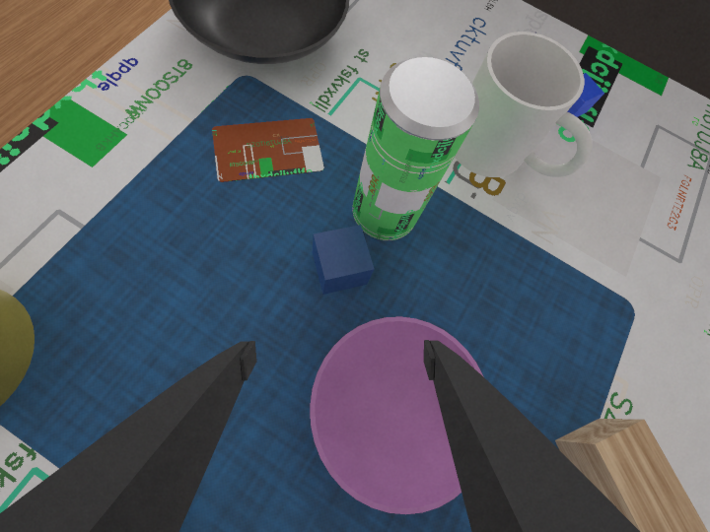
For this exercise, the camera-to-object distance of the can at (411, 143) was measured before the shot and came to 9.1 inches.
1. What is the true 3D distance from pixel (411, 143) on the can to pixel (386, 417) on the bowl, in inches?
7.8
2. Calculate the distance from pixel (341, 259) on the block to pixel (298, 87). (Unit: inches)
8.2
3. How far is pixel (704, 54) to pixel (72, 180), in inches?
31.2
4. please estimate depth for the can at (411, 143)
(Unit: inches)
9.1
